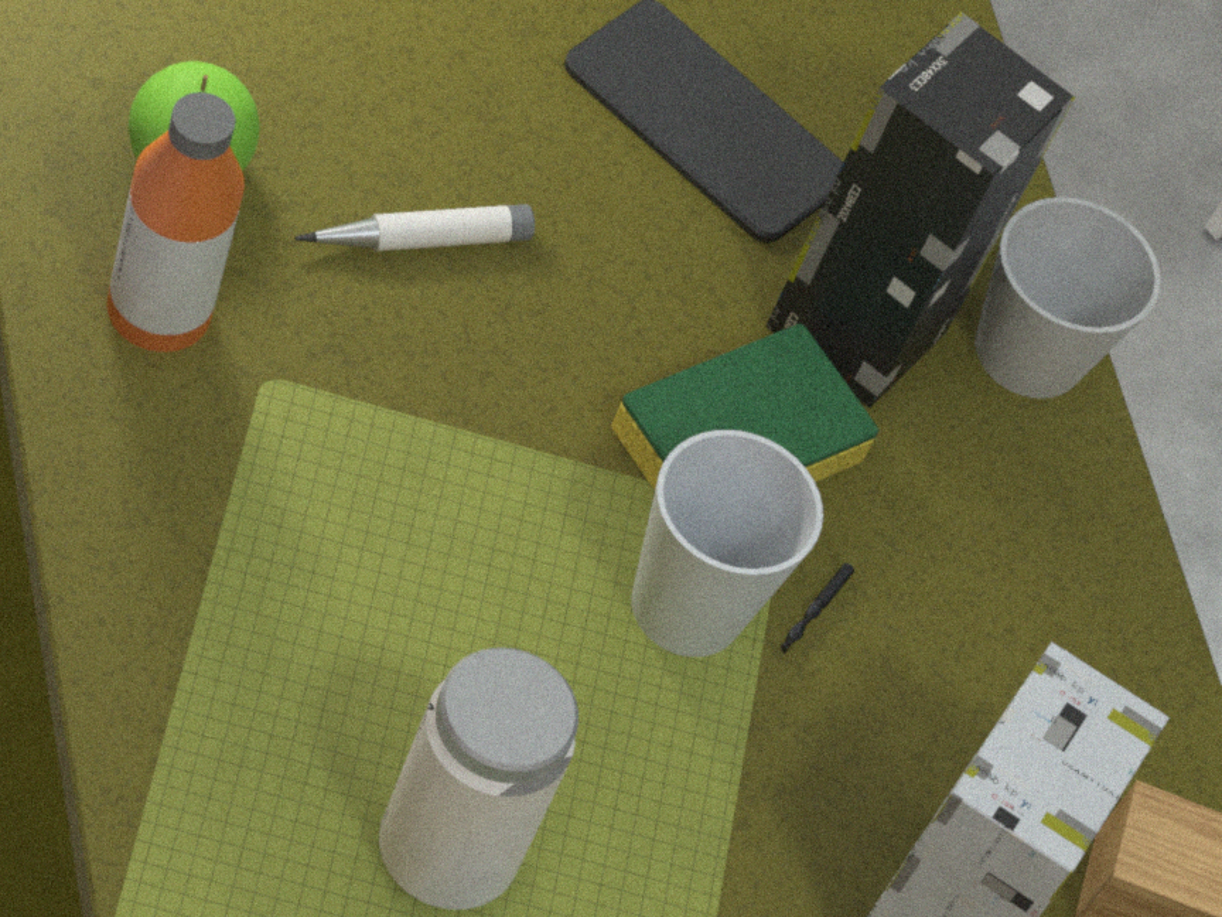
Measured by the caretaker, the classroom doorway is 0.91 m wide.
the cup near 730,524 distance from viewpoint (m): 1.79
